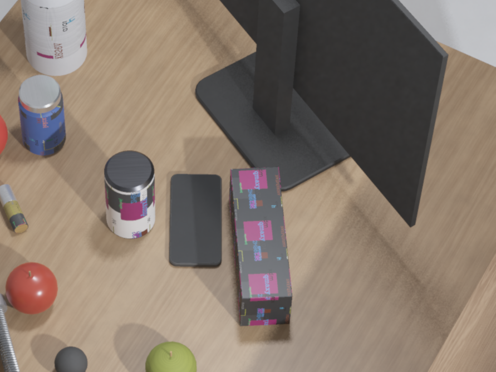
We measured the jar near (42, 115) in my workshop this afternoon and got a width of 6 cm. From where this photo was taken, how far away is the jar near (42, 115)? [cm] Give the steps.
Physical size ≈ 6.0 cm, as given
Edge pixels: (20, 117), (63, 112)
Size in the image = √((63 − 20)² + (117 − 112)²) = 43 px
Focal length ≈ 1890 px
Depth = focal length × physical size / size in the image = 1890 × 6.0 / 43 = 263.7 cm
